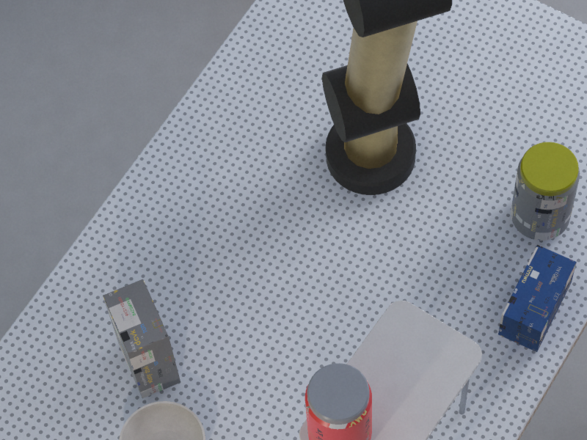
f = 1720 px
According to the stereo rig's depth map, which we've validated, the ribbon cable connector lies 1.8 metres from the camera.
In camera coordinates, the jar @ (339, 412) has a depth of 2.1 metres.
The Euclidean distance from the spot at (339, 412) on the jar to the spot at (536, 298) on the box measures 0.5 metres.
